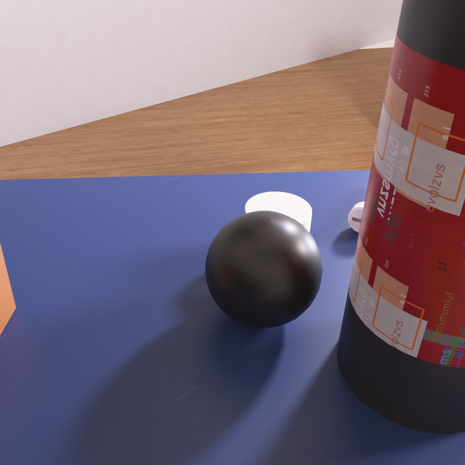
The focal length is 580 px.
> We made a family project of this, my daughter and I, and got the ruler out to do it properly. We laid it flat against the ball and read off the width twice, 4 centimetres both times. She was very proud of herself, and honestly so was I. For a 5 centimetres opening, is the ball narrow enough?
yes
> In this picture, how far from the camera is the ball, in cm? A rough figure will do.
19 centimetres
